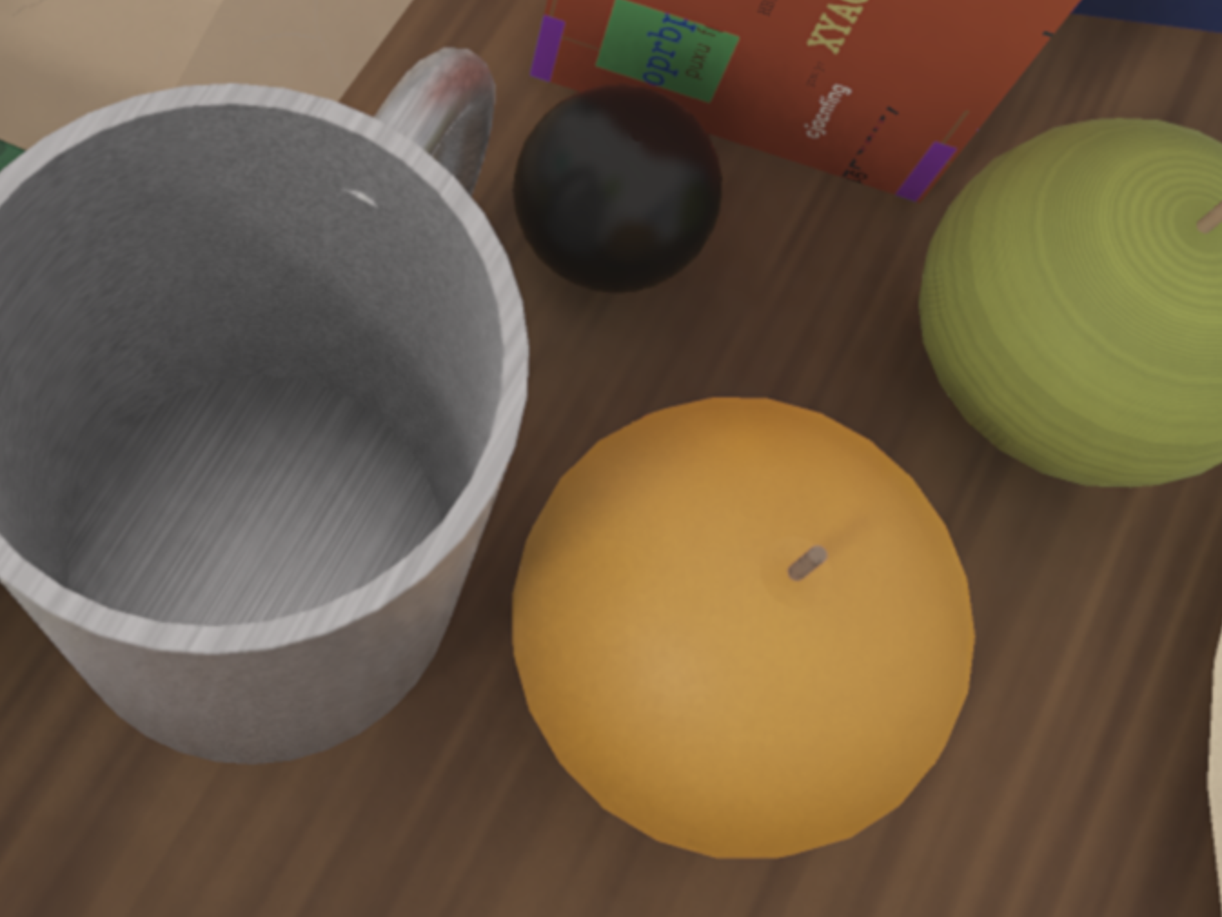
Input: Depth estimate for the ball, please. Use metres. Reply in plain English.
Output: The distance between the lens and the ball is 0.265 meters.
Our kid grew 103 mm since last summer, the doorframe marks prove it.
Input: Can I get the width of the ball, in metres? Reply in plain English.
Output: The width of the ball is 0.038 meters.
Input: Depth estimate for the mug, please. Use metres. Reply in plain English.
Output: The depth of the mug is 0.279 meters.
